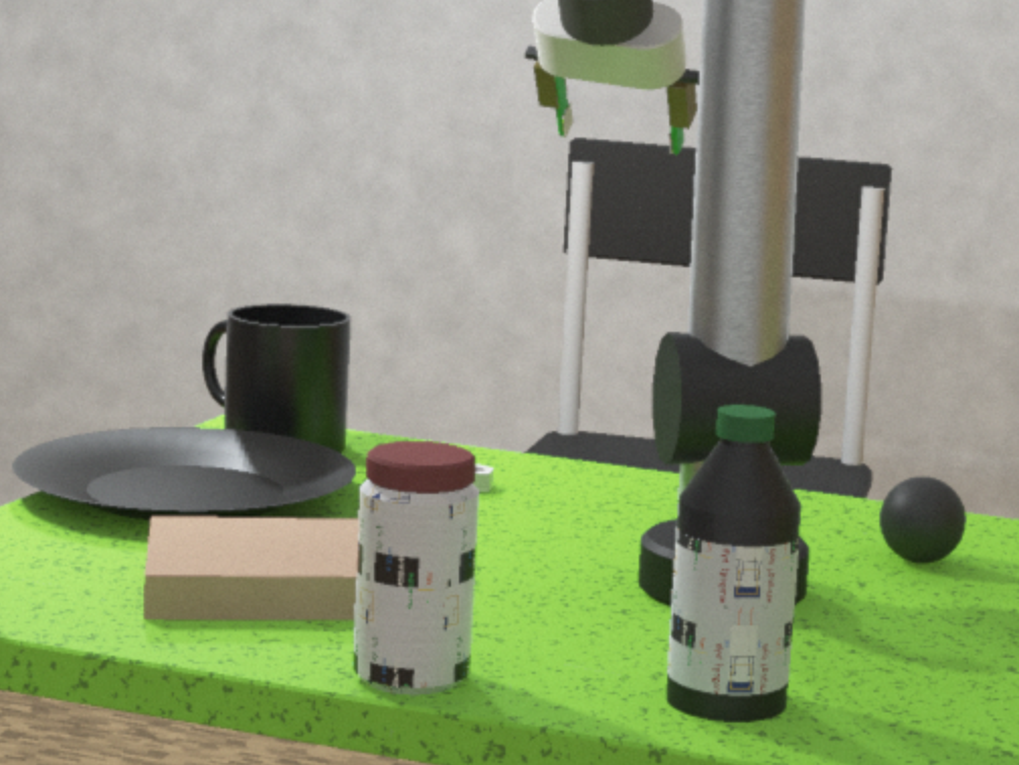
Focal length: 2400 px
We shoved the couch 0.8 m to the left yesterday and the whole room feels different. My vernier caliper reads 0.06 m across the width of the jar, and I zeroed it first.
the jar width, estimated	0.06 m
